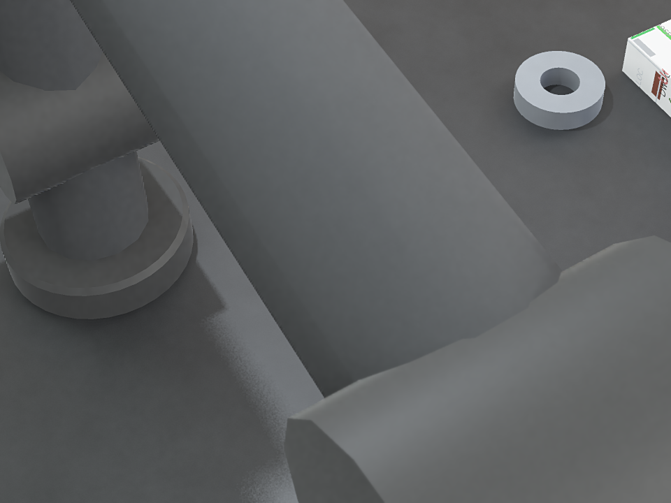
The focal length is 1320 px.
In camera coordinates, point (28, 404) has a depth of 89.7 centimetres.
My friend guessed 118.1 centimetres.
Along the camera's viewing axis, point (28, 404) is 89.7 centimetres out.
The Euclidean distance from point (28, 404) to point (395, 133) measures 57.1 centimetres.
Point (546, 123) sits 104.3 centimetres from the camera.
